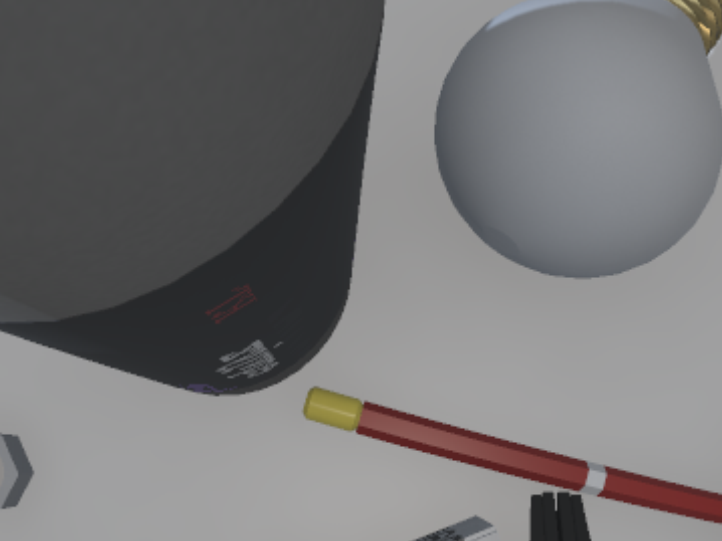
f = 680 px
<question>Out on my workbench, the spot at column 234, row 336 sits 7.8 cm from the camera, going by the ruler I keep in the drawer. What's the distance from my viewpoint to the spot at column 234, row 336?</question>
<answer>7.8 cm</answer>
